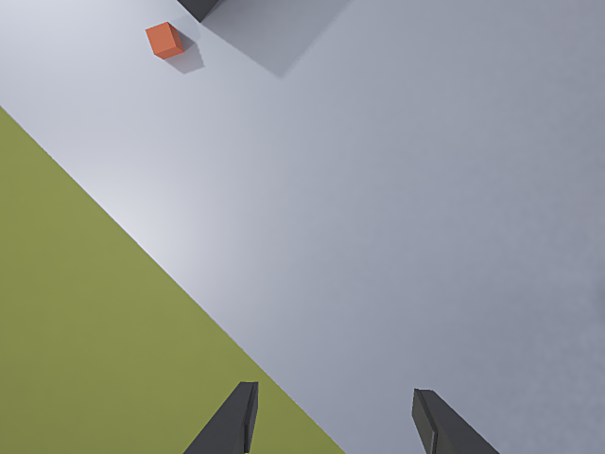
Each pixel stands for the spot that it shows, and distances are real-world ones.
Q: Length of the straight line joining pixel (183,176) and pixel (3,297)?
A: Looks like 106.4cm.
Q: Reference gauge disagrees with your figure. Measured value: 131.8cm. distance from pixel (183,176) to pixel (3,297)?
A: I get 131.8cm.
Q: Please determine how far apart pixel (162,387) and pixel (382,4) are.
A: Straight line: 142.9cm.
